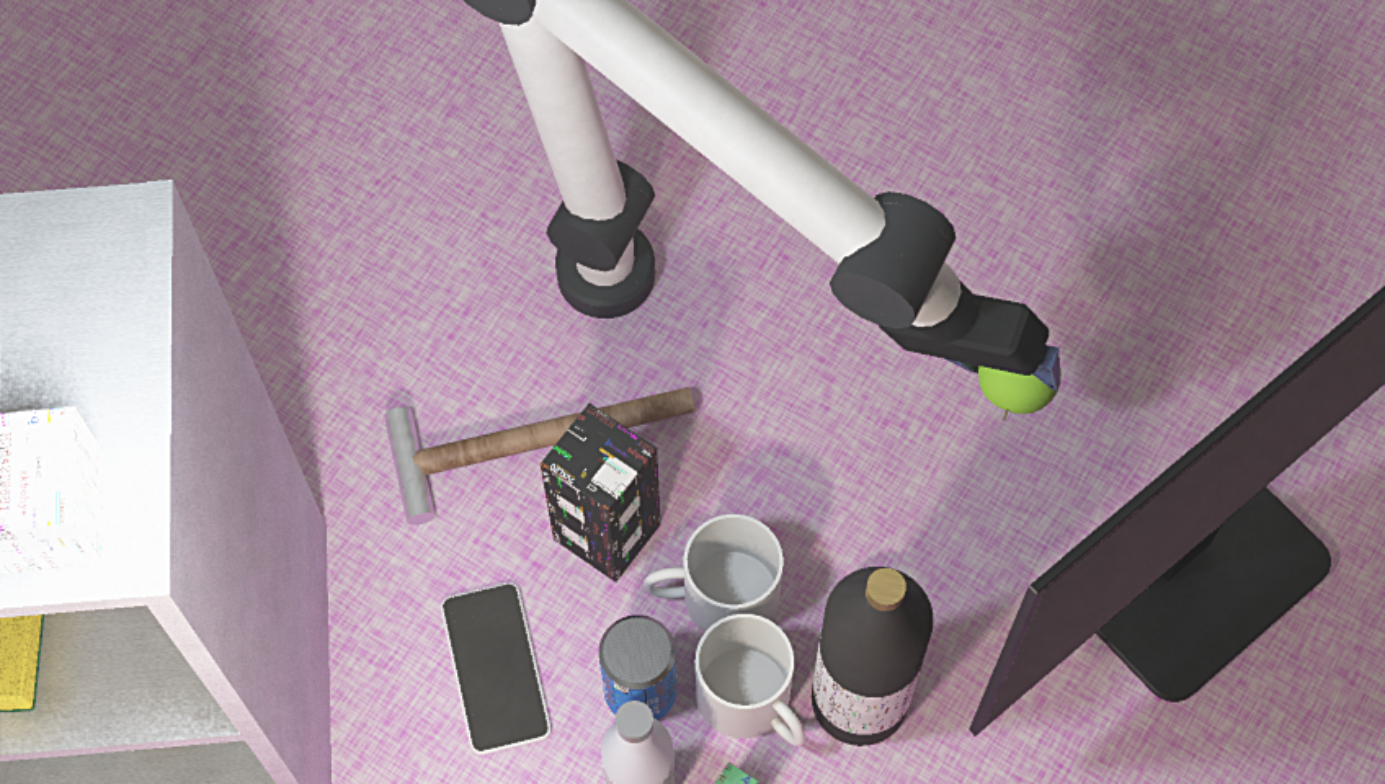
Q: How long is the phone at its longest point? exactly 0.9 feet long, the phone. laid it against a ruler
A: 0.9 feet
